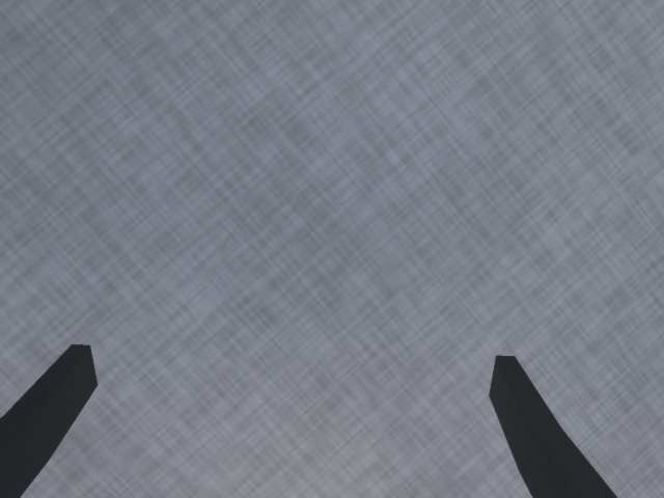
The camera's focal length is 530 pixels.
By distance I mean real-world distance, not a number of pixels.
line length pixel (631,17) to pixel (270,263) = 13.2 cm
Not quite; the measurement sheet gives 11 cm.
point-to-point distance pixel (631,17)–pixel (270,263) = 11 cm
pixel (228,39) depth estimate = 12.3 cm
